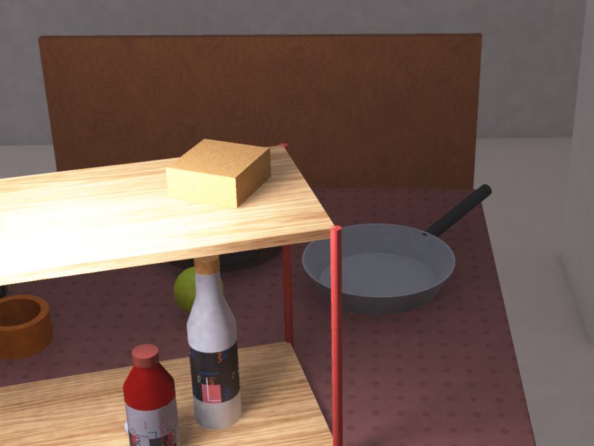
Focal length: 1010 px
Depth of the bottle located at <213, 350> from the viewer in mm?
1219 millimeters.
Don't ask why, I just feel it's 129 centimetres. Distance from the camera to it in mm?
1219 millimeters.
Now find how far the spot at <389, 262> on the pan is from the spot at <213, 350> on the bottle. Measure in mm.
516 millimeters.
